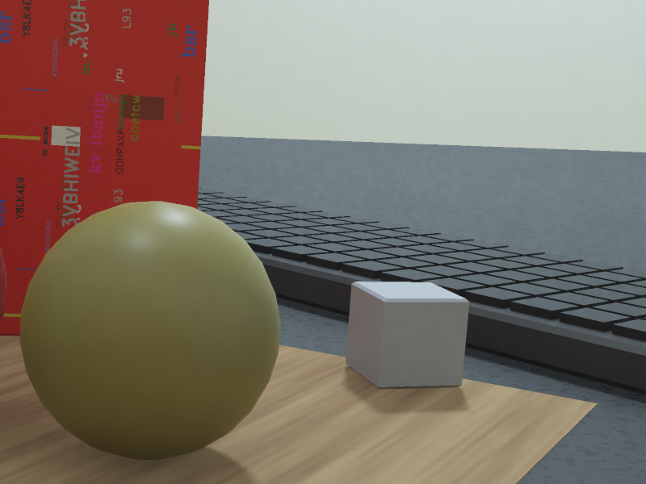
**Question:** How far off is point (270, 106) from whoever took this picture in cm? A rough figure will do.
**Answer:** I'd estimate 342 centimetres.

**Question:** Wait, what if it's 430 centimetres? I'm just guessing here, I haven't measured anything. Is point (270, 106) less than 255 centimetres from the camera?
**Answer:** nope

